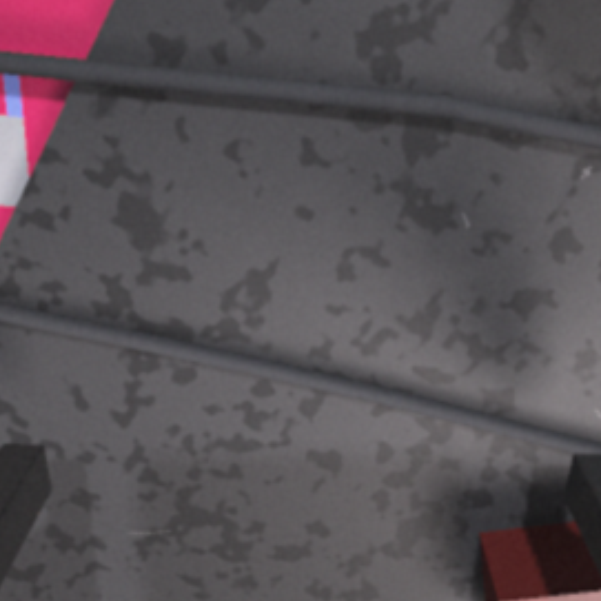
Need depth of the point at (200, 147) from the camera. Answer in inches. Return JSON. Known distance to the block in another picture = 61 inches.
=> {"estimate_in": 4.3}
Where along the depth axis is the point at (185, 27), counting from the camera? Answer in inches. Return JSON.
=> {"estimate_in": 4}
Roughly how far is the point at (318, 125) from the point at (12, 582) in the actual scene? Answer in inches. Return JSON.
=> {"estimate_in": 4.7}
